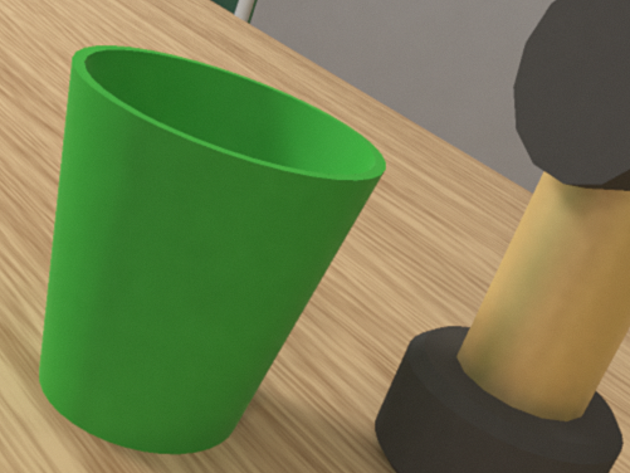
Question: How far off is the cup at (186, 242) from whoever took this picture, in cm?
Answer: 22.1

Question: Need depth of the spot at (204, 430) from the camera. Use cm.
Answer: 25.5

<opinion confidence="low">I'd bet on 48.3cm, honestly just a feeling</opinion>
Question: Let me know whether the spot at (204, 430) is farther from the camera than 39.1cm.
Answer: No.

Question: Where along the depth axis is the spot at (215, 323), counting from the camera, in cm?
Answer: 23.4

